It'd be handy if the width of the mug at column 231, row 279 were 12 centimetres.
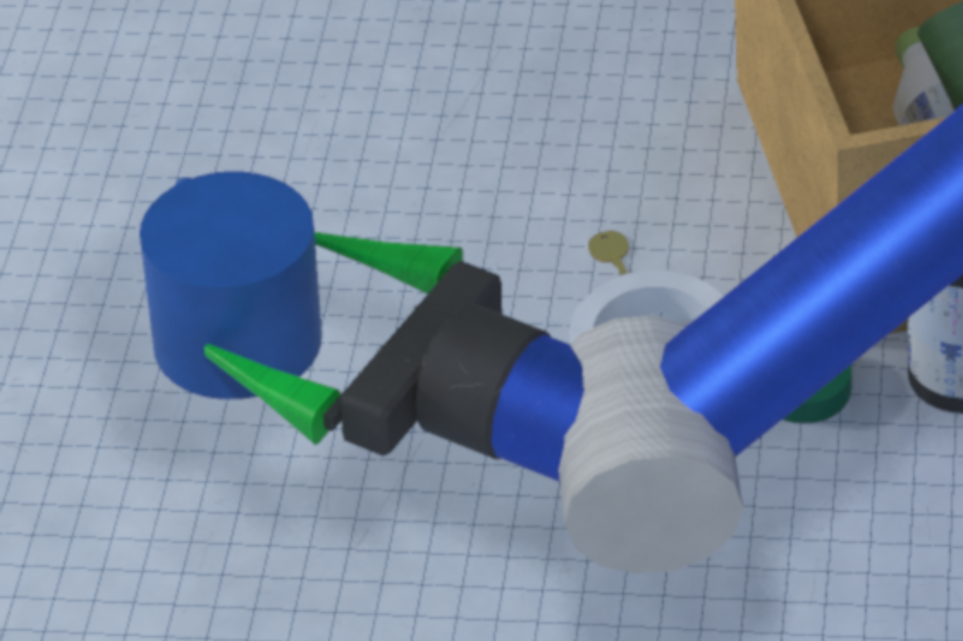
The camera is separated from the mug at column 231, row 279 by 170 centimetres.
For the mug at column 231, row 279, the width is 9 centimetres.
